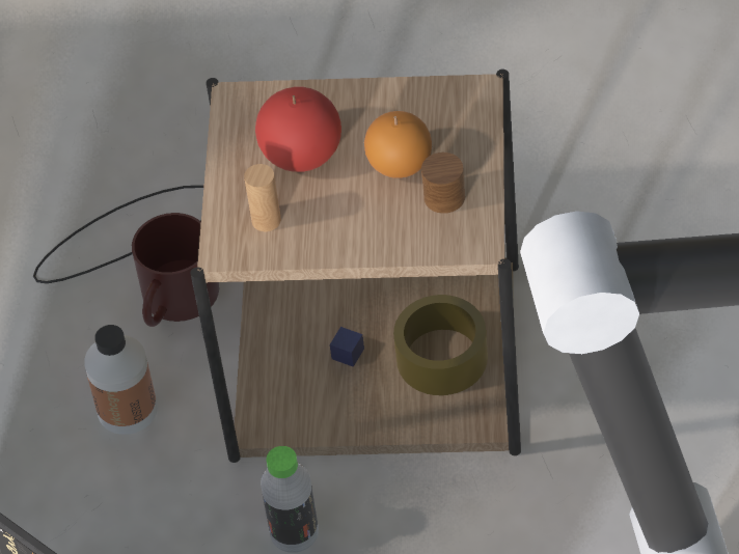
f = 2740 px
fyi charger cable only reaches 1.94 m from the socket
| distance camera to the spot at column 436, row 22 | 3.24 m |
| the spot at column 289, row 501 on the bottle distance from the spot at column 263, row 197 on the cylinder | 0.32 m |
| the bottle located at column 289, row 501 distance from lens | 2.73 m |
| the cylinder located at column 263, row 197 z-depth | 2.61 m |
